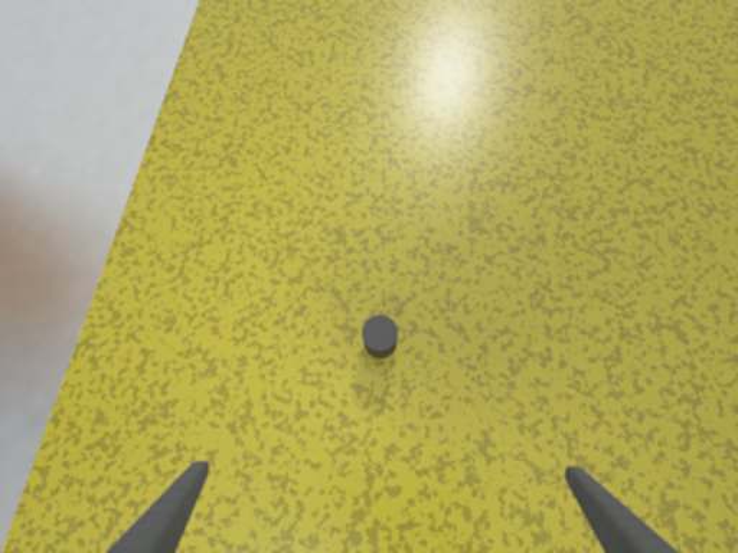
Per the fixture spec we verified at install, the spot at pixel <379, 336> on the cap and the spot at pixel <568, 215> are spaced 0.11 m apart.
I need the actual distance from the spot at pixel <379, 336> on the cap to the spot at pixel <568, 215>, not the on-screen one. 0.11 m.
